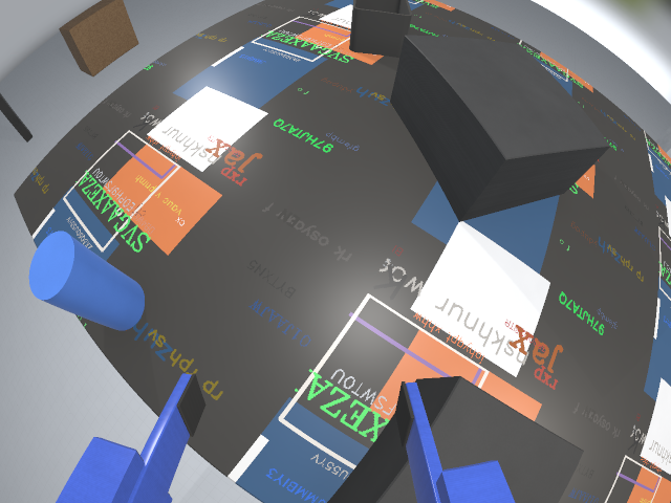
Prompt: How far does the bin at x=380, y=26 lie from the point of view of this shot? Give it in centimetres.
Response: 30.7cm

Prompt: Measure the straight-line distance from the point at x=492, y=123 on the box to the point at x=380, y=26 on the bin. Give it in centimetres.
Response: 22.9cm

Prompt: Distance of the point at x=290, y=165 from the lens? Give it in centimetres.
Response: 26.3cm

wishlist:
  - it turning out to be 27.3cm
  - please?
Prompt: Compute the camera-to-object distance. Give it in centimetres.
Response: 26.3cm

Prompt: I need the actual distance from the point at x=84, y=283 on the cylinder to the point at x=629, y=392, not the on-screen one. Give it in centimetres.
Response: 45.3cm

